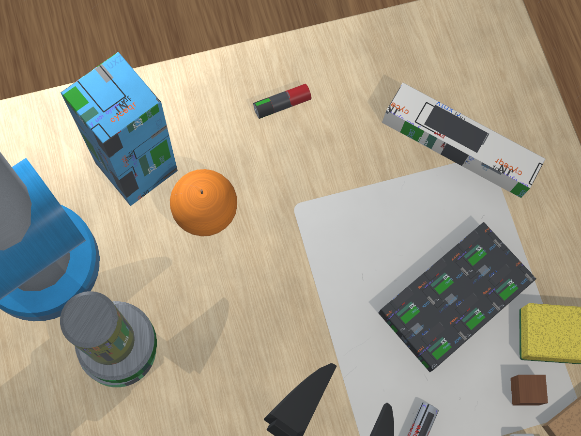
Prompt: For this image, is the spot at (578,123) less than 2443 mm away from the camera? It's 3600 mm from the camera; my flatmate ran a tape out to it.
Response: no

